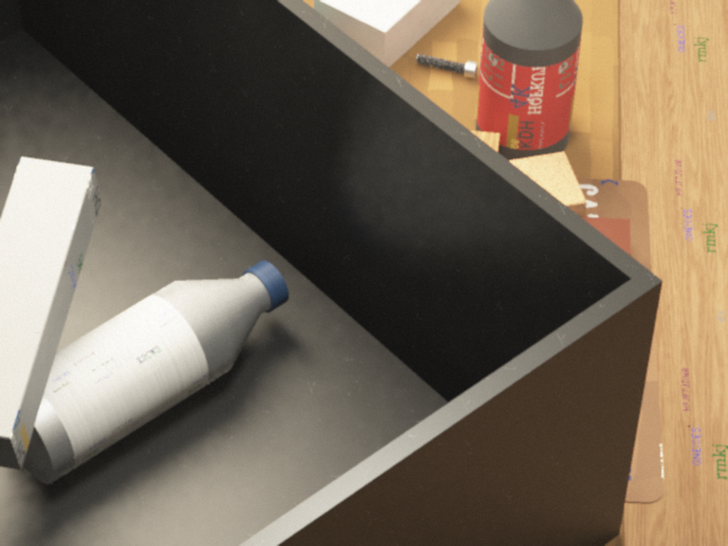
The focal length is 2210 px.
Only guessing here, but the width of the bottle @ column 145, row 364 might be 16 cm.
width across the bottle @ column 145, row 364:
6 cm.
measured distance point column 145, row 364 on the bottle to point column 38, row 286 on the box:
8 cm.
